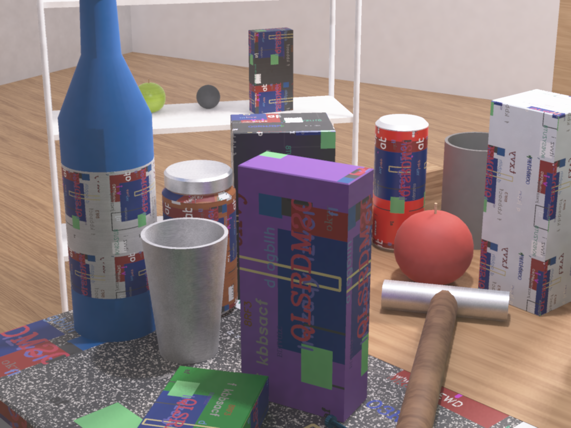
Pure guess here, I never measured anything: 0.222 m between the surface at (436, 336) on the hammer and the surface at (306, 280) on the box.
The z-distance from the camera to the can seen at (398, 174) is 1.019 m.
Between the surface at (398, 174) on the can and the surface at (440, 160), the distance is 2.784 m.
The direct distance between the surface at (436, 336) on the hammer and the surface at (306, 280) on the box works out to 0.151 m.
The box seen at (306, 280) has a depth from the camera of 0.722 m.
